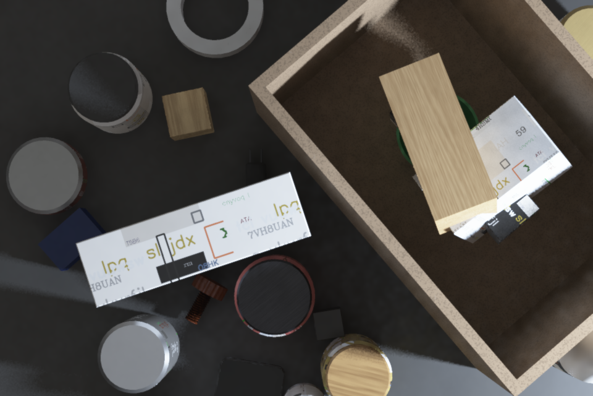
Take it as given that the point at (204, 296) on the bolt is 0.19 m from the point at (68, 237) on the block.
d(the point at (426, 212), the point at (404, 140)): 0.25 m.
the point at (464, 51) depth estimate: 1.45 m.
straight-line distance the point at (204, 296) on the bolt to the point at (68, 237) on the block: 0.19 m.
